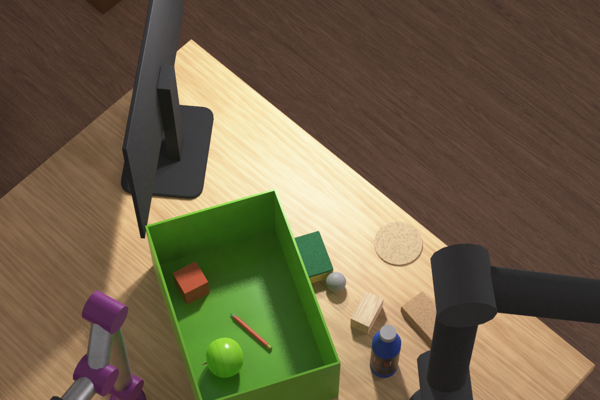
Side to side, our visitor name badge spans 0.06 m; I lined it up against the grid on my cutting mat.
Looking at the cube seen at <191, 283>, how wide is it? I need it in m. 0.06 m.
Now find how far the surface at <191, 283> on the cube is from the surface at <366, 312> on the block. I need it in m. 0.35 m.
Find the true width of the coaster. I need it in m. 0.1 m.
